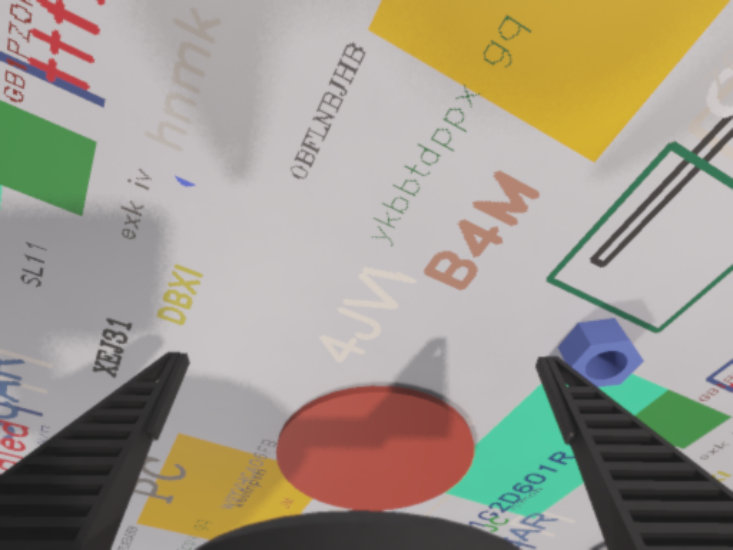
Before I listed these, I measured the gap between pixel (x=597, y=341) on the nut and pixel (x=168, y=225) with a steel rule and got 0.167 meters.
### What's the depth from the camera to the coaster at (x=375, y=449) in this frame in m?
It's 0.234 meters away.

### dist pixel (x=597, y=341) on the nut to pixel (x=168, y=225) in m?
It comes to 0.167 meters.

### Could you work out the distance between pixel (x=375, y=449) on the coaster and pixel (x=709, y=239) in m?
It comes to 0.169 meters.

